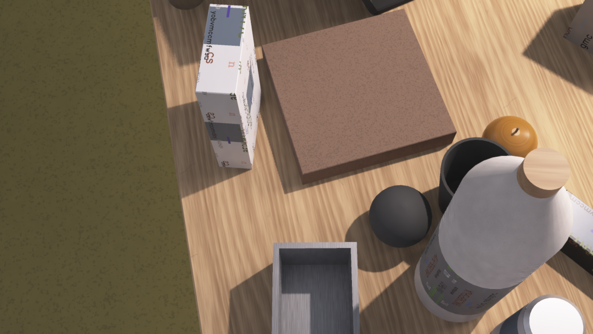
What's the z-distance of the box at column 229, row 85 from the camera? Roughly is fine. Measured from the camera, the box at column 229, row 85 is 62 cm away.
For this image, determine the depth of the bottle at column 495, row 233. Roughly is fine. Seen from the camera, the bottle at column 495, row 233 lies at a depth of 49 cm.
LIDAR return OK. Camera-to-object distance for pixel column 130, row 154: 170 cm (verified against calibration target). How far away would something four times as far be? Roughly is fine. That comes to 680 cm.
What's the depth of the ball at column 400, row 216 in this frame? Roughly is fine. The scene depth at the ball at column 400, row 216 is 68 cm.
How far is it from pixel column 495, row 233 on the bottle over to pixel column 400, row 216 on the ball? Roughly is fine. The distance from pixel column 495, row 233 on the bottle to pixel column 400, row 216 on the ball is 20 cm.
